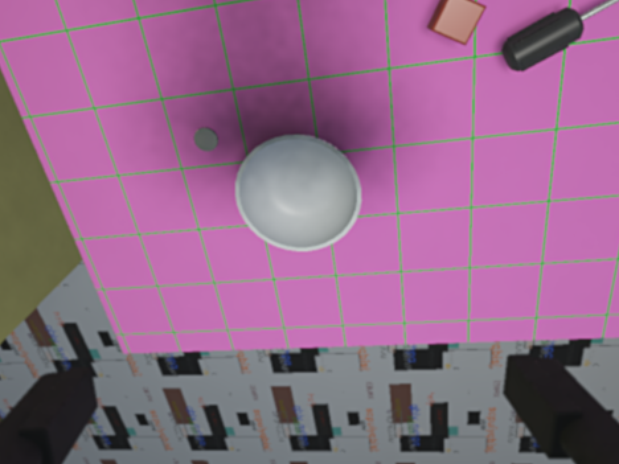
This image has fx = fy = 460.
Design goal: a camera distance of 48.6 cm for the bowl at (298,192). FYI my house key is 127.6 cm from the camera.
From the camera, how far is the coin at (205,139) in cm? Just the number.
35

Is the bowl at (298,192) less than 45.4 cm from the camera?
Yes.

